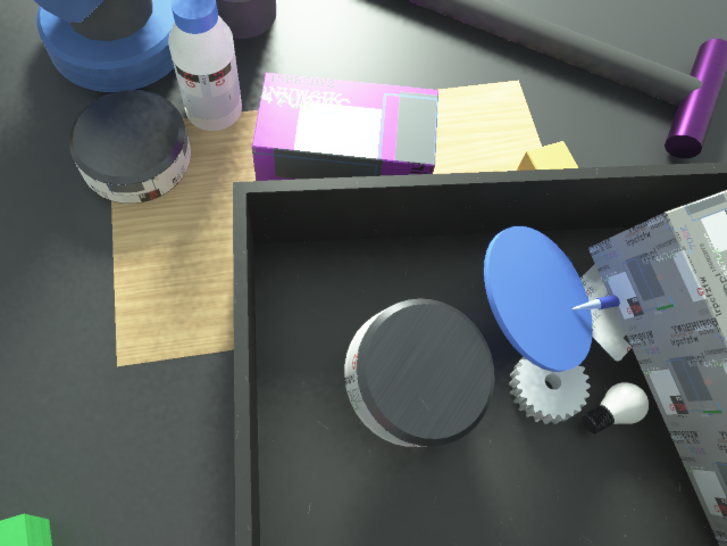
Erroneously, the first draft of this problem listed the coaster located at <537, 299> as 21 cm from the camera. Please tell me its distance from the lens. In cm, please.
~41.6 cm
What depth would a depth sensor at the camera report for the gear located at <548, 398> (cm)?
~44 cm
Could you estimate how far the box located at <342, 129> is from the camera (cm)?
~45.6 cm
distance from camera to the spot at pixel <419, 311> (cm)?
~39.3 cm
